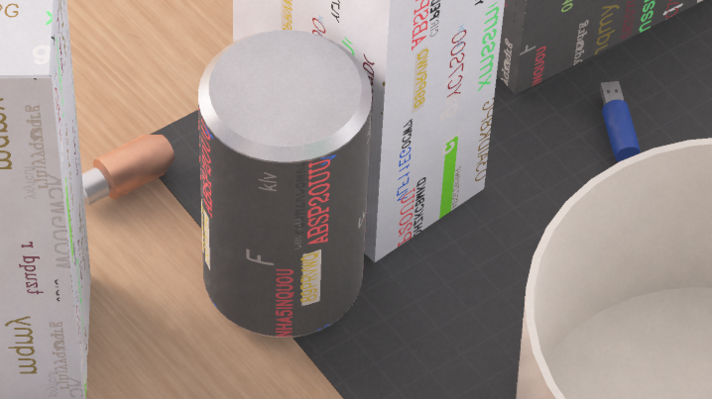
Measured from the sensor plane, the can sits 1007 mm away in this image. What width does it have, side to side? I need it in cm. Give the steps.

Distance ≈ 100.7 cm (your figure)
Edges: (200, 183), (367, 183)
Size in the image = 367 − 200 = 167 px
Focal length ≈ 2590 px
Physical size = distance × size in the image ÷ focal length = 100.7 × 167 ÷ 2590 = 6.5 cm
